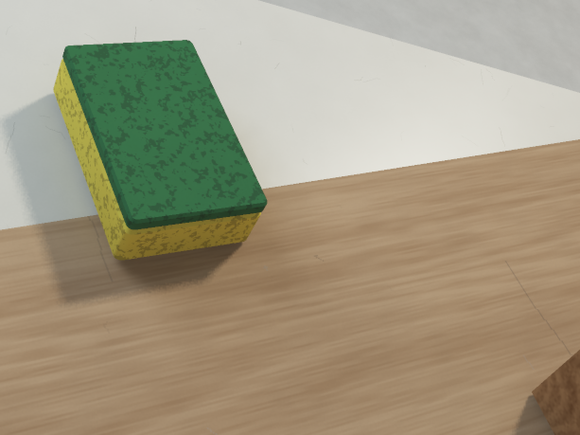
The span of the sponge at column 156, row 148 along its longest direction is 90 millimetres.
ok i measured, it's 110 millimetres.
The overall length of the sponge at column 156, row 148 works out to 110 millimetres.
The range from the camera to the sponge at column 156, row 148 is 469 millimetres.
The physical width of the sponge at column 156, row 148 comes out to 74 millimetres.
